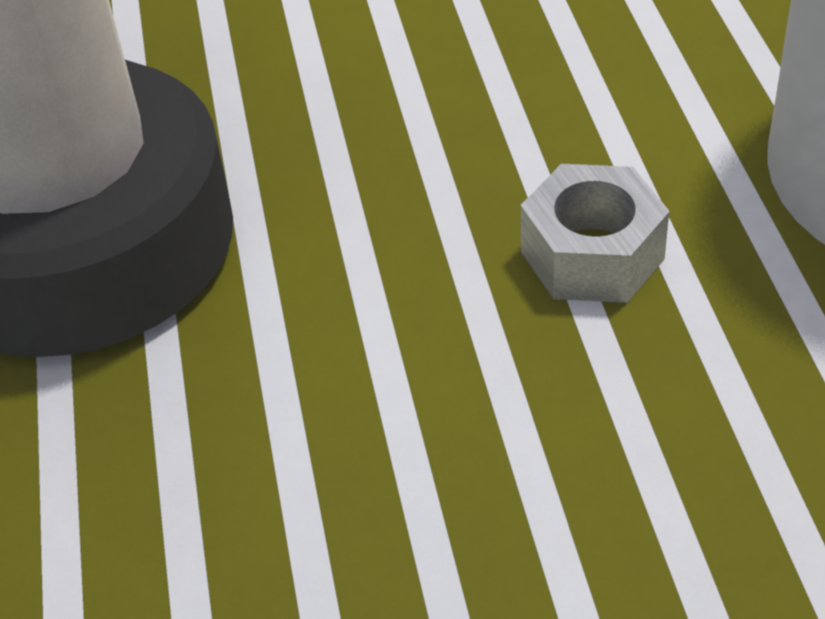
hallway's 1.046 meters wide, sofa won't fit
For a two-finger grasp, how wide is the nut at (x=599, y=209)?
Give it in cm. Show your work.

Distance ≈ 35.0 cm
Edge pixels: (520, 229), (666, 236)
Size in pixels = √((666 - 520)² + (236 - 229)²) = 146 px
Focal length ≈ 1400 px
Actual size = distance × size in pixels / focal length = 35.0 × 146 / 1400 = 3.6 cm
